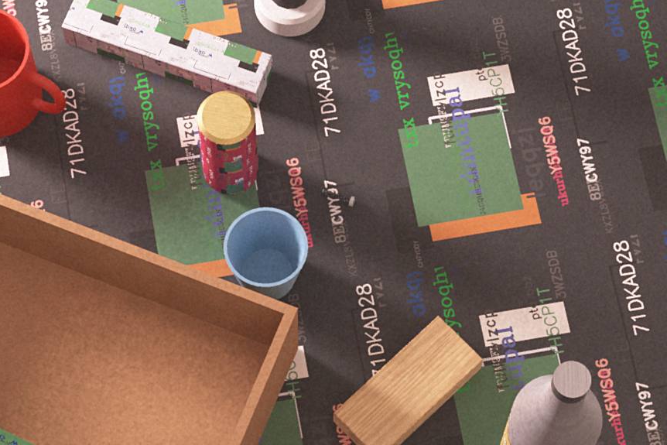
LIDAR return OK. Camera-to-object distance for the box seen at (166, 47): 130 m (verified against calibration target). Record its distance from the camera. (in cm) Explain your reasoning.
130 m can't be right, so I'll go by the picture.
Actual span ≈ 20.6 cm
Edges: (67, 14), (267, 82)
Apparent span = sqrt((267 - 67)^2 + (82 - 14)^2) = 211 px
Focal length ≈ 2210 px
Depth = focal length * actual span / apparent span = 2210 * 20.6 / 211 = 215.8 cm
